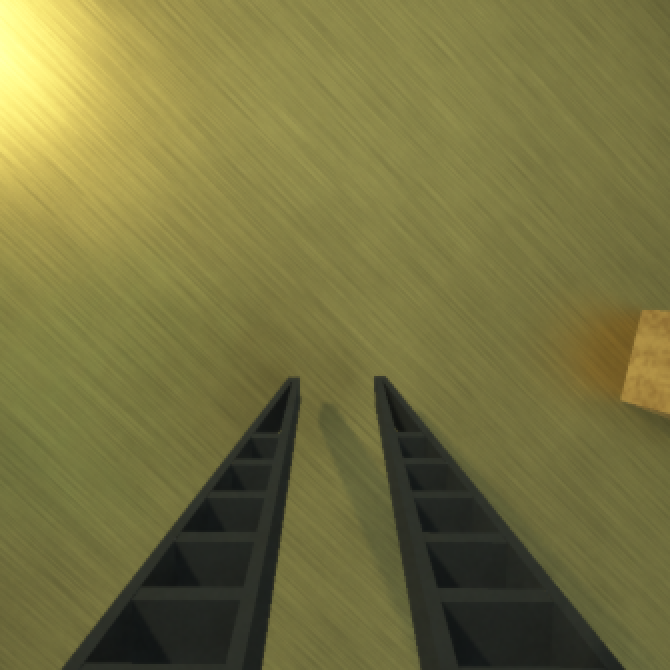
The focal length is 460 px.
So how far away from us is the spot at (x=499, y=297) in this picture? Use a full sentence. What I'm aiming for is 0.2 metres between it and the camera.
The depth at the spot at (x=499, y=297) is 0.151 metres.

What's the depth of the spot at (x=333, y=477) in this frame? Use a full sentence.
The spot at (x=333, y=477) sits 0.145 metres from the camera.

